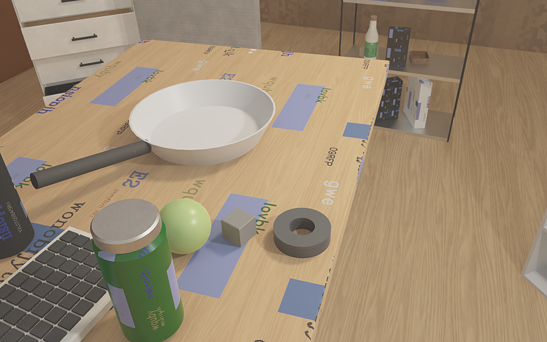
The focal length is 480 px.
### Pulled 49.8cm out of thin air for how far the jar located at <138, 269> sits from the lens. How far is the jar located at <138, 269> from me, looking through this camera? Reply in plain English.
The jar located at <138, 269> is at a depth of 41.4cm.

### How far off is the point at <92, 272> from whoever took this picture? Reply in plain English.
The depth of the point at <92, 272> is 54cm.

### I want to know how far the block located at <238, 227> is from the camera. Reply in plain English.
The camera sees the block located at <238, 227> at a depth of 57.5cm.

